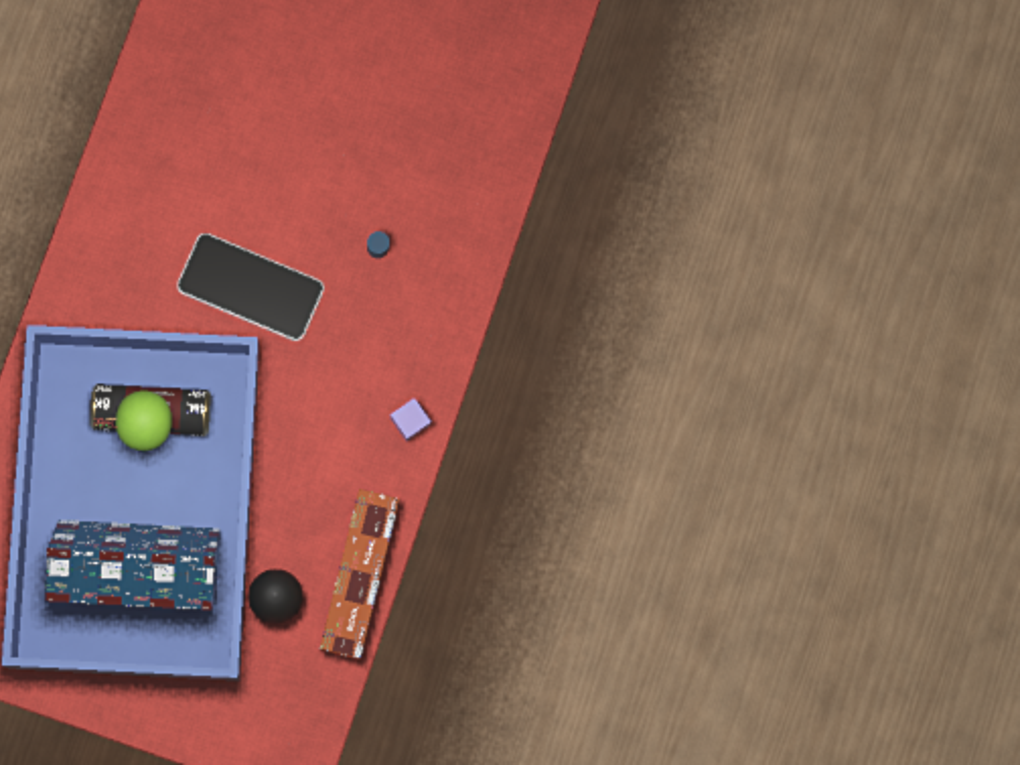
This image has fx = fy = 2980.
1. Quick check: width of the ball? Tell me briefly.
It measures about 0.06 m.
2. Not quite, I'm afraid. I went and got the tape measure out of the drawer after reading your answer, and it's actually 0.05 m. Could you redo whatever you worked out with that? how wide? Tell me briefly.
0.05 m wide.
